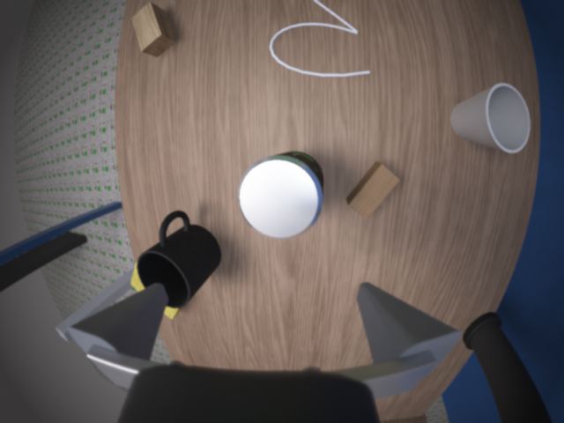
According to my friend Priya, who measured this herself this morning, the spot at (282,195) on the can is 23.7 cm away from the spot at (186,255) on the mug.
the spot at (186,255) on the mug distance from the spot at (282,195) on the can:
23.7 cm.
